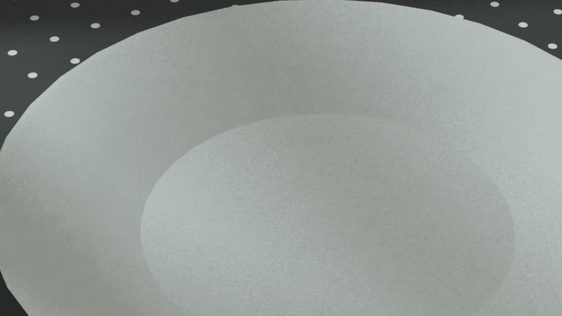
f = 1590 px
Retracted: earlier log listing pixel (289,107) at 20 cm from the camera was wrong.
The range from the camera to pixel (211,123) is 42 cm.
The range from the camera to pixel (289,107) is 43 cm.
